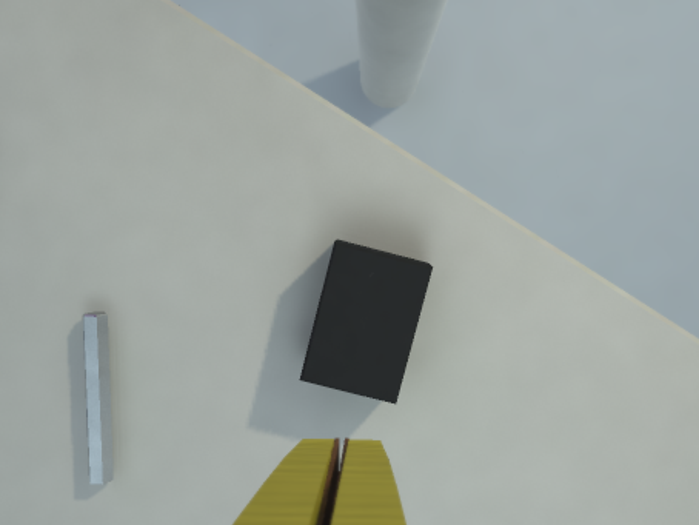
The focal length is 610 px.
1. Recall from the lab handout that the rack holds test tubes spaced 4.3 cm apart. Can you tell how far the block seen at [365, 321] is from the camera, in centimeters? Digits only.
20.1
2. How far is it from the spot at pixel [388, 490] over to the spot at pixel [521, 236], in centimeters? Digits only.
14.4
